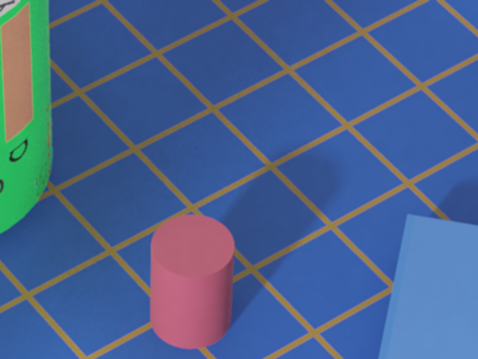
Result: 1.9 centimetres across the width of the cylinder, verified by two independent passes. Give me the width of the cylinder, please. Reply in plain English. It's 1.9 centimetres, as stated.
